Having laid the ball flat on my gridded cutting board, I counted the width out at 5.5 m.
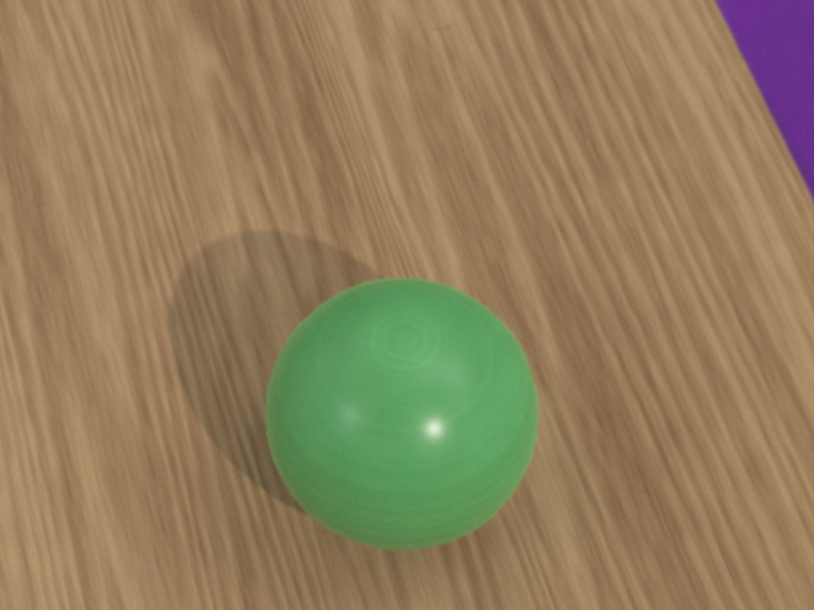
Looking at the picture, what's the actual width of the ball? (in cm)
It looks closer to 5.5 cm, so I'd double-check that 5.5 m.
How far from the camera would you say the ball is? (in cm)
40.7 cm.
